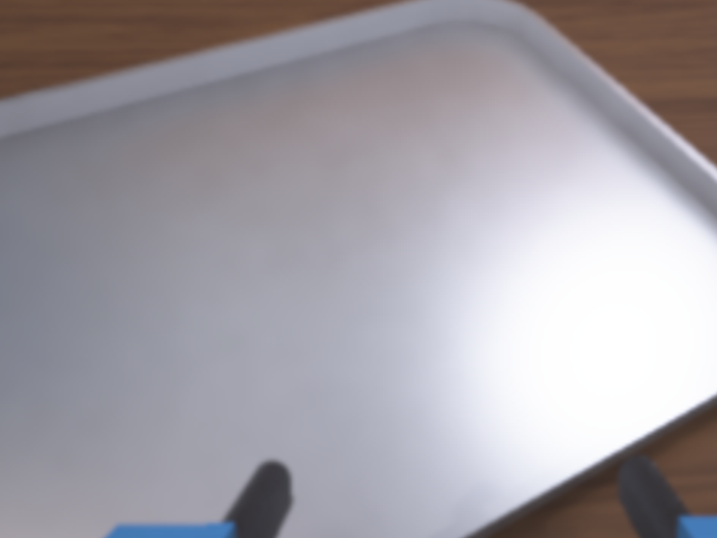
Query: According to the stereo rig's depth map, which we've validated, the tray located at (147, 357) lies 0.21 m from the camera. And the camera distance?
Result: 0.21 m
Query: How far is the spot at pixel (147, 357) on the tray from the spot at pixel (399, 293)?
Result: about 0.09 m
